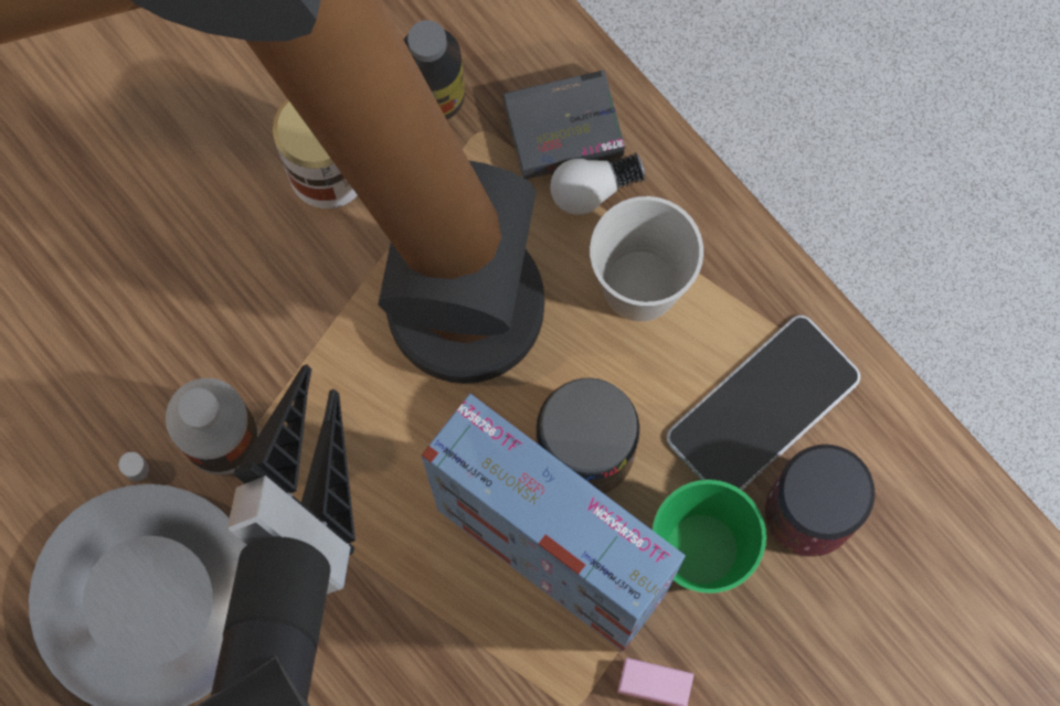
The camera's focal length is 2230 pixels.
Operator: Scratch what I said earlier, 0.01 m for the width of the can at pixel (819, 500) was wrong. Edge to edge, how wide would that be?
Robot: ~0.07 m
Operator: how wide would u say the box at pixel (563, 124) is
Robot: ~0.09 m
